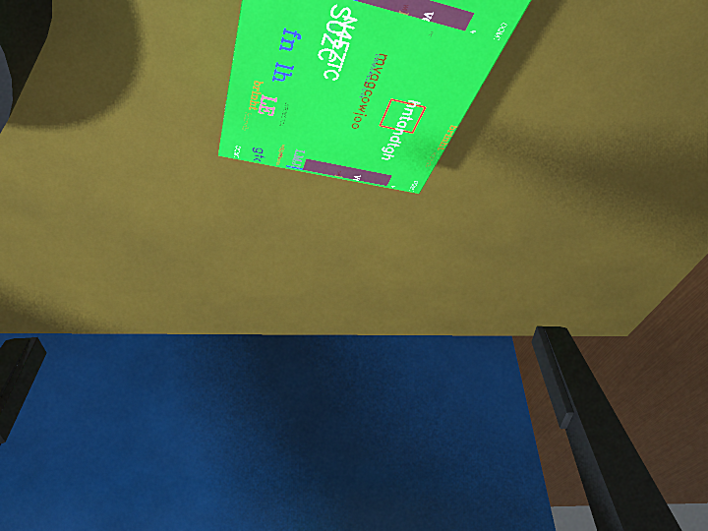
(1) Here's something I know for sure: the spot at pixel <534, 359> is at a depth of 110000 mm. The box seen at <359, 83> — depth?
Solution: 205 mm
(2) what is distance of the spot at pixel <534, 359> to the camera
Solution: That 110000 mm doesn't fit this picture. I'd estimate 2321 mm.
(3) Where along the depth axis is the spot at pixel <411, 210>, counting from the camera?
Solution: 315 mm
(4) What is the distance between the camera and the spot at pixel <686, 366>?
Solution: 2433 mm
